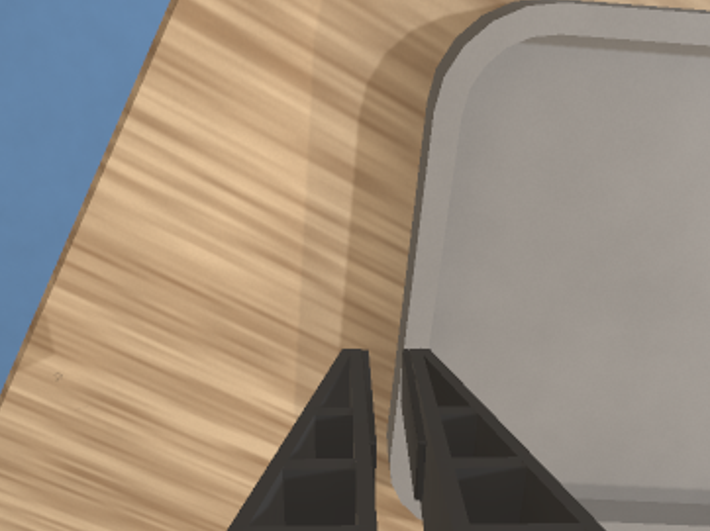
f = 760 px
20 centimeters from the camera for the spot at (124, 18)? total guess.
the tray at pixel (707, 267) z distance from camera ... 22 centimeters.
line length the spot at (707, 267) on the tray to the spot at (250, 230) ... 13.1 centimeters.
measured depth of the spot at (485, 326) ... 22.5 centimeters.
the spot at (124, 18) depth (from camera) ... 106.7 centimeters.
